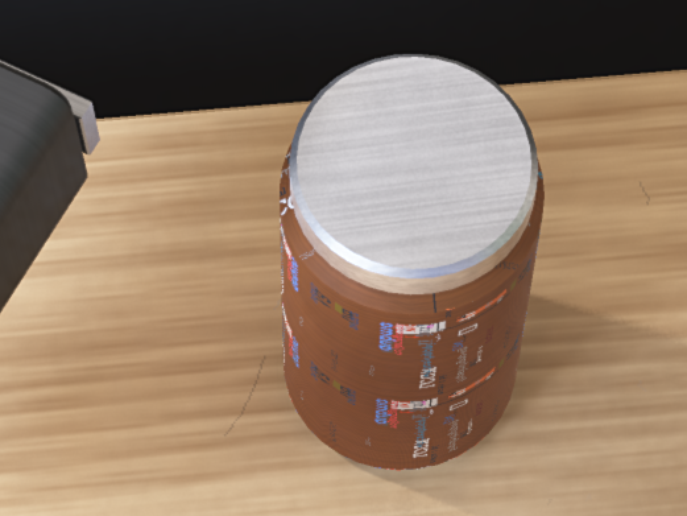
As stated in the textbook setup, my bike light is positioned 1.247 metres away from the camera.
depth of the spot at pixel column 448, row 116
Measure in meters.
approx. 0.86 metres

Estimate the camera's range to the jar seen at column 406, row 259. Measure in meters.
approx. 0.842 metres

